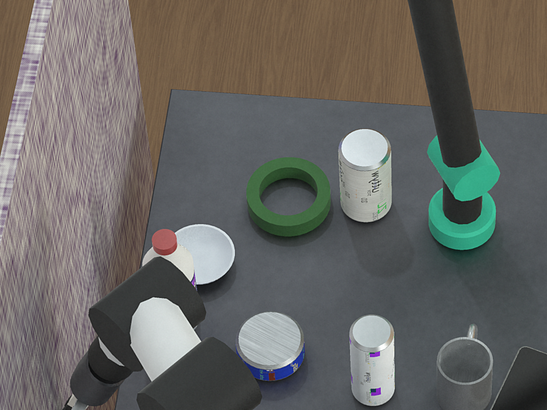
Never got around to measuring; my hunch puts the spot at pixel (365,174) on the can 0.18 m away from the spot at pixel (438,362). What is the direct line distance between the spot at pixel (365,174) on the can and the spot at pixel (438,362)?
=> 0.27 m
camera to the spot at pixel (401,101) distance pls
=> 4.36 m
